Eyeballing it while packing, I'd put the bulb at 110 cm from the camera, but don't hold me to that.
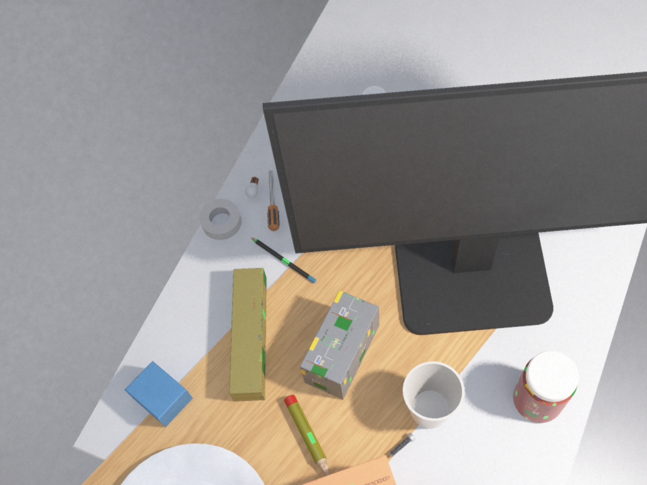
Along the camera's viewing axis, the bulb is 124 cm out.
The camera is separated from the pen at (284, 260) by 119 cm.
